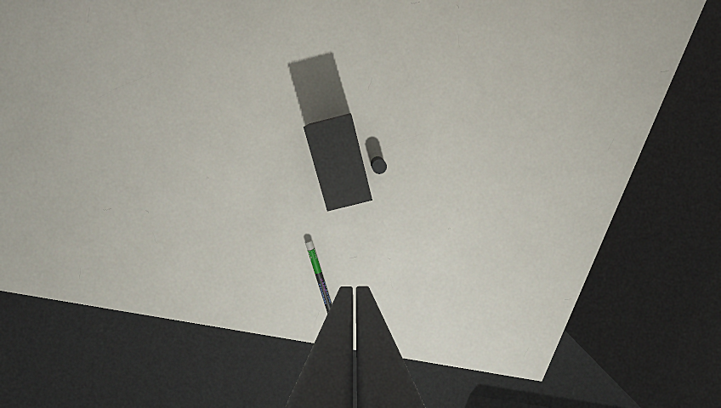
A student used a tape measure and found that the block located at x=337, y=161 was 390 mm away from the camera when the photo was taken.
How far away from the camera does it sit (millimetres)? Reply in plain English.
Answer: Measured from the camera, the block located at x=337, y=161 is 390 mm away.
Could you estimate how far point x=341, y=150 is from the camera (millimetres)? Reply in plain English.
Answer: Along the camera's viewing axis, point x=341, y=150 is 387 mm out.
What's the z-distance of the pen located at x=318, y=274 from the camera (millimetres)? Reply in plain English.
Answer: The pen located at x=318, y=274 is at a depth of 489 mm.
